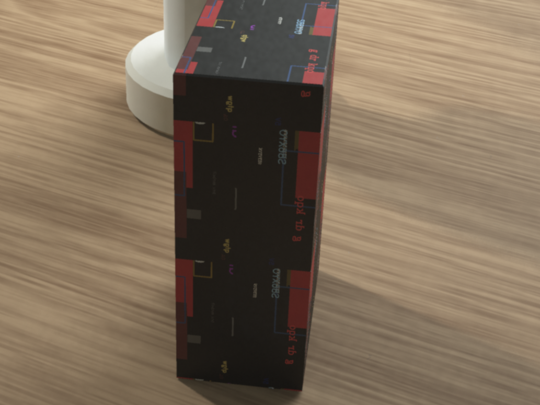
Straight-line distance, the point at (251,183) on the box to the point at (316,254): 8.4 centimetres.
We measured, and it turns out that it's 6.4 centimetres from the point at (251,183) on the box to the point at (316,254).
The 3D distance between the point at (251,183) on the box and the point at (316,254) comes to 6.4 centimetres.
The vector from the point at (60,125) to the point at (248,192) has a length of 23.5 centimetres.
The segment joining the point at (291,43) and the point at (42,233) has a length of 17.4 centimetres.
